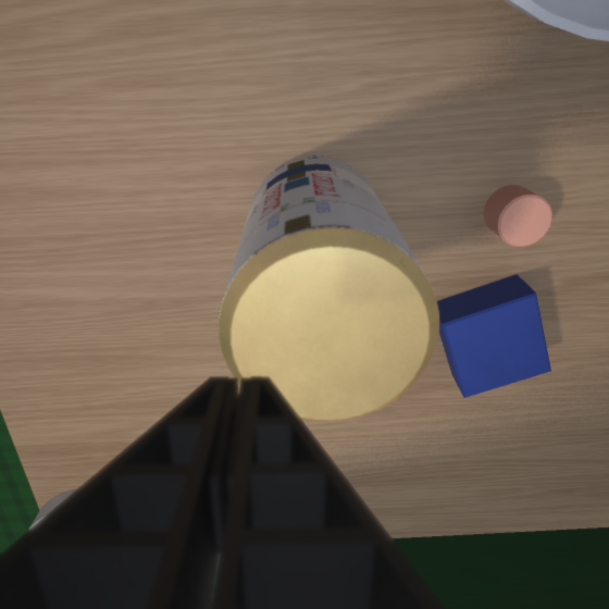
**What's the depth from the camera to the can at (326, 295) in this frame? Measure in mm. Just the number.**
140

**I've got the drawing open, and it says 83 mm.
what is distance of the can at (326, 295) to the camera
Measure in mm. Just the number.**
83

